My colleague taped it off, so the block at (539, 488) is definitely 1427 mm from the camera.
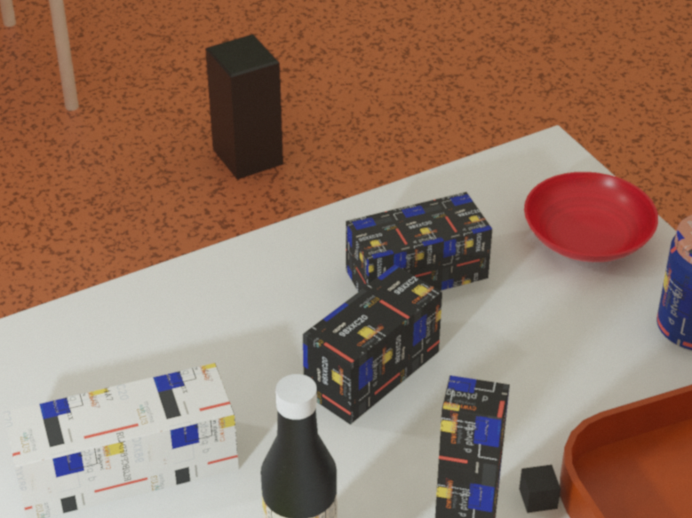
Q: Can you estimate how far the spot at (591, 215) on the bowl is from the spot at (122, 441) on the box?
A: 670 mm
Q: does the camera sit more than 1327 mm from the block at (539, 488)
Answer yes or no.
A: yes
